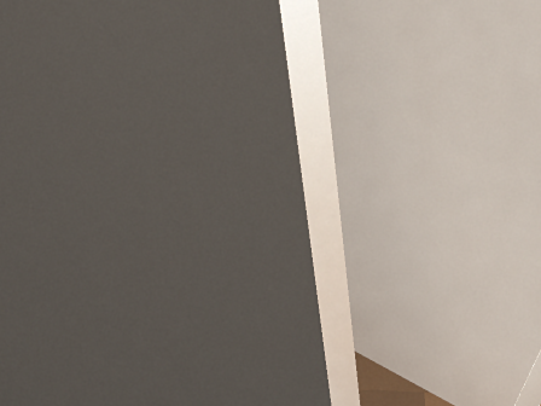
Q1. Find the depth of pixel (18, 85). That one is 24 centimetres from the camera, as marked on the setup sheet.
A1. 24 centimetres.

